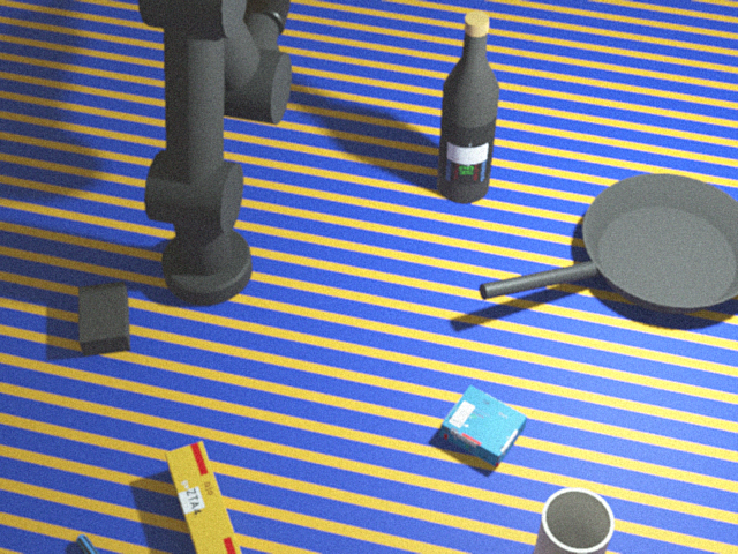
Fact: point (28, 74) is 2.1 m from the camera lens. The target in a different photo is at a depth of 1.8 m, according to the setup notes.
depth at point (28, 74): 2.1 m
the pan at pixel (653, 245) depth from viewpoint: 1.83 m
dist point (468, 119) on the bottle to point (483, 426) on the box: 0.46 m
